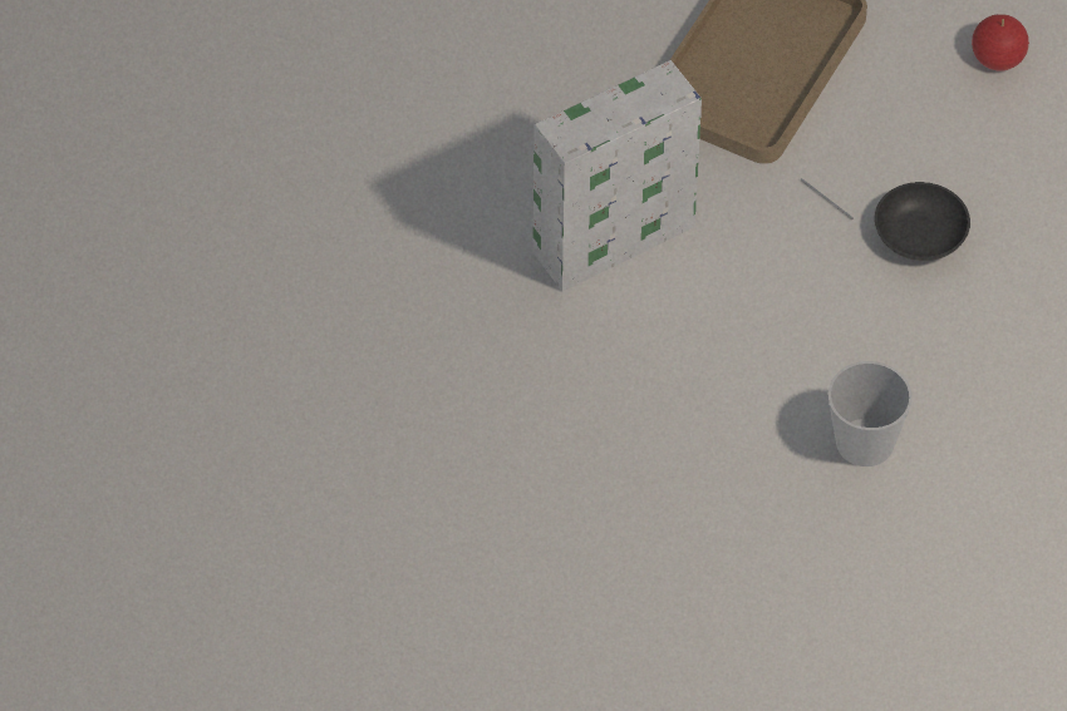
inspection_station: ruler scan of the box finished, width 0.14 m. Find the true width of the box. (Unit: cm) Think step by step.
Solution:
Physical size ≈ 14.0 cm (your figure)
So the width is 14.0 cm.
